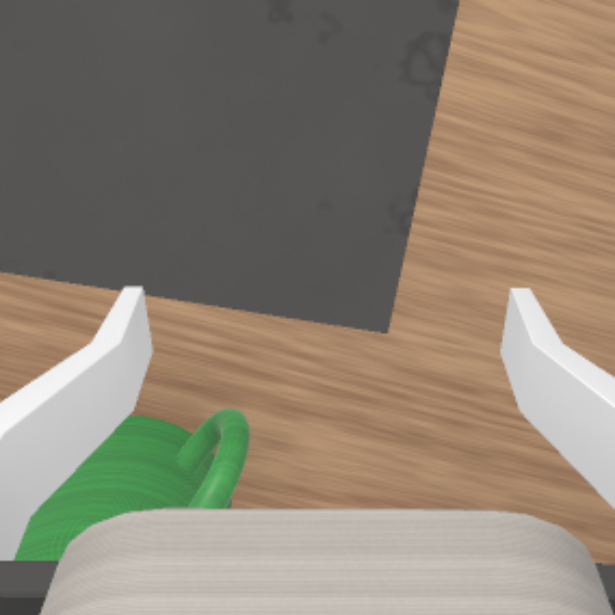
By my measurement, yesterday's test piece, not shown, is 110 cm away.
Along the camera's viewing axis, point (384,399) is 30 cm out.
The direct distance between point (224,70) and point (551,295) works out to 16 cm.
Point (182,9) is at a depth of 24 cm.
